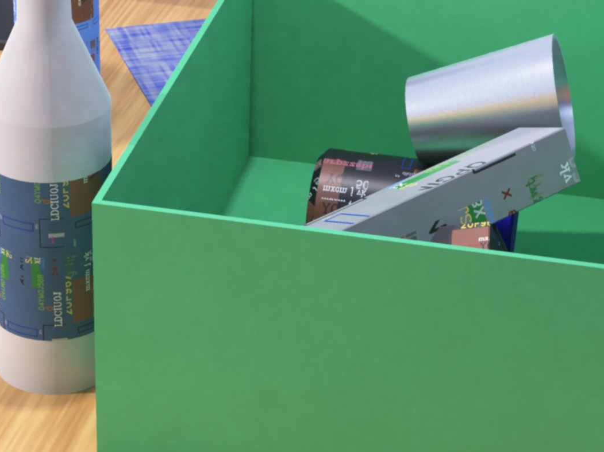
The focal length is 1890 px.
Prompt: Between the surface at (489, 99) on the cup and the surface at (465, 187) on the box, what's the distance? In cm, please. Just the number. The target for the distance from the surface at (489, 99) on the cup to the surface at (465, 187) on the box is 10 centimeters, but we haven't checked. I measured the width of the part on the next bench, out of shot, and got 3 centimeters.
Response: 12

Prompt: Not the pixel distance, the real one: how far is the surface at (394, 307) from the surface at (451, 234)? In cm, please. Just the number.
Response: 9

